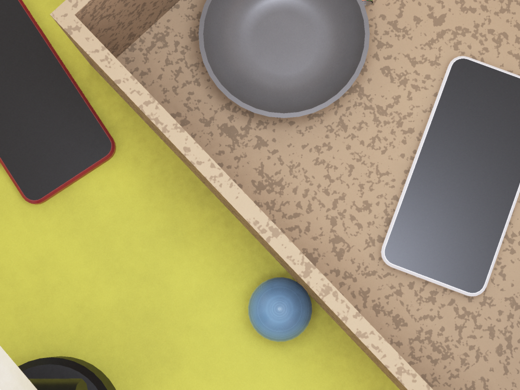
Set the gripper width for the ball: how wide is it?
It measures about 0.039 m.
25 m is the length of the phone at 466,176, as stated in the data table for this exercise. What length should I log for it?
25 m can't be right. It looks like about 0.145 m.
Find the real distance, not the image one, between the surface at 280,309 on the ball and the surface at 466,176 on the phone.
My estimate is 0.148 m.
